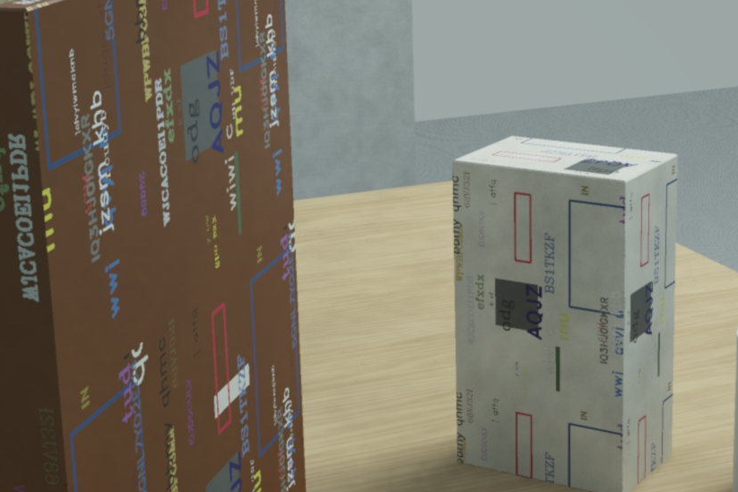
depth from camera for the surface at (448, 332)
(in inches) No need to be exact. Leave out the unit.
44
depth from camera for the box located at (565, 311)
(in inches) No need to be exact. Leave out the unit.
33
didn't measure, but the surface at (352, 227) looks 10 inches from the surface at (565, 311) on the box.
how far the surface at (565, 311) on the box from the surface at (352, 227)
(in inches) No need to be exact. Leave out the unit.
21
